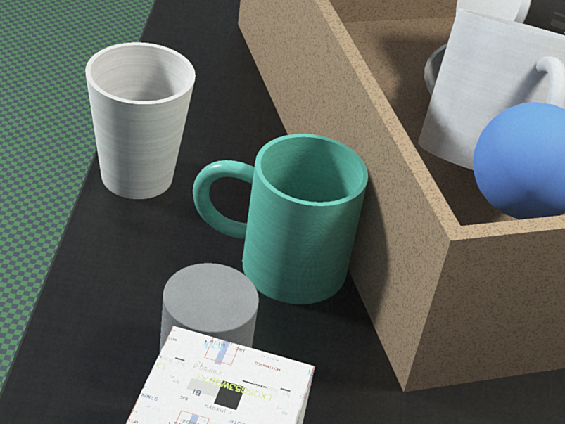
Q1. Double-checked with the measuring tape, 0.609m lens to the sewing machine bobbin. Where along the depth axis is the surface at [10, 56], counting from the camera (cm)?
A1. Approx. 226.2 cm.

